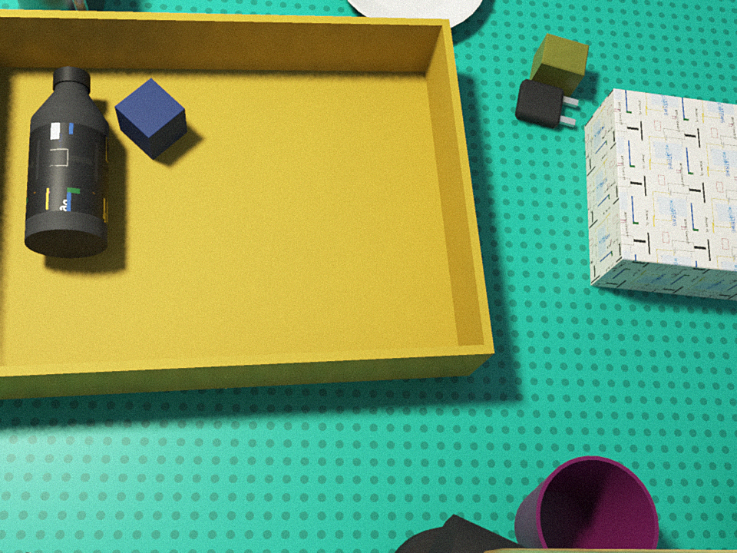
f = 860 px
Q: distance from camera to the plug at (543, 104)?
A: 803 millimetres
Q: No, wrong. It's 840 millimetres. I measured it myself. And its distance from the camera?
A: 840 millimetres
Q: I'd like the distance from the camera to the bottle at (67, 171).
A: 689 millimetres
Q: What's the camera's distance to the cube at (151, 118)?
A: 740 millimetres
